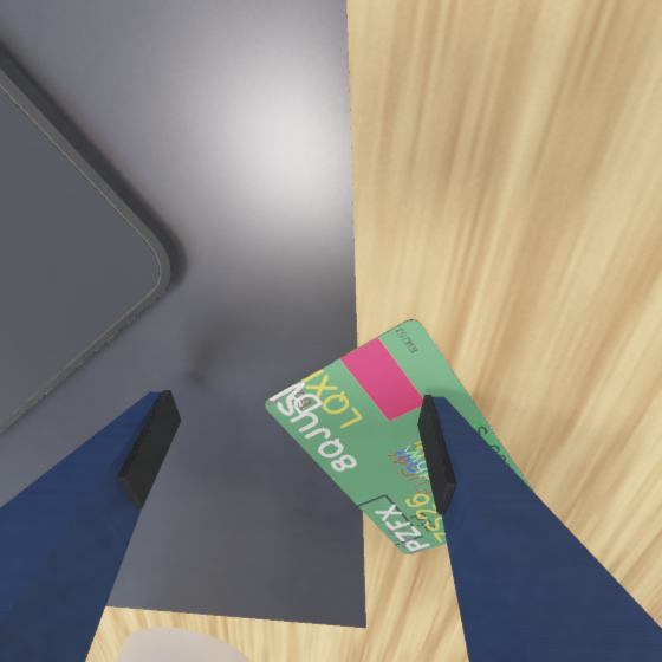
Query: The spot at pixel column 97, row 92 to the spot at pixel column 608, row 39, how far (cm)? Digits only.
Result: 10.2
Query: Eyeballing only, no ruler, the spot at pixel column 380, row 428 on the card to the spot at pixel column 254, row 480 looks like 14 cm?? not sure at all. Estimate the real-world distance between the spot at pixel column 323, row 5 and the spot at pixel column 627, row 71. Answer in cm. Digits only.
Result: 5.8
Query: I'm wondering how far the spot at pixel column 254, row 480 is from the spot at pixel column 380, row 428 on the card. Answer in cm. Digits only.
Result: 5.1
